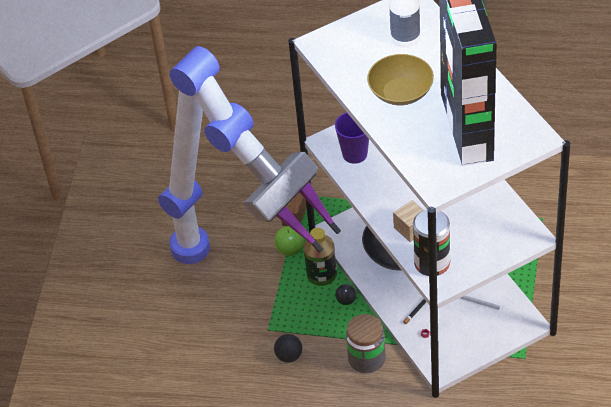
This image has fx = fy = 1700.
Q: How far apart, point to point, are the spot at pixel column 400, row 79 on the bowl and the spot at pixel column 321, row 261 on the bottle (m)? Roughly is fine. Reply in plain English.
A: The distance is about 0.5 m.
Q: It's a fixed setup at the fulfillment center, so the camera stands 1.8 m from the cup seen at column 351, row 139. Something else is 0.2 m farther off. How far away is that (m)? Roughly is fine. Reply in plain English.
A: Going by the figure you gave, it's 2 m.
